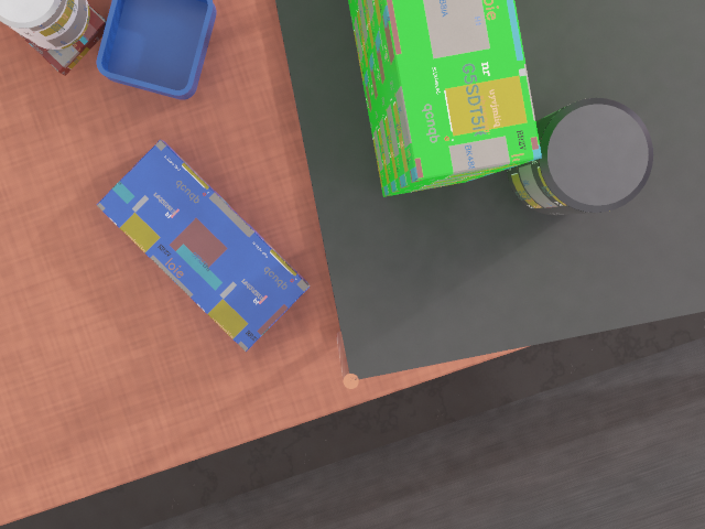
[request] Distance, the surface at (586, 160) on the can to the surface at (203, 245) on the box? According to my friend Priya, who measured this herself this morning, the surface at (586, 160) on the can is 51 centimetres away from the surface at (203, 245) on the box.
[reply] 51 centimetres
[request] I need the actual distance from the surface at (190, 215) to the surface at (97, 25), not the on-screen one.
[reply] approximately 20.4 centimetres
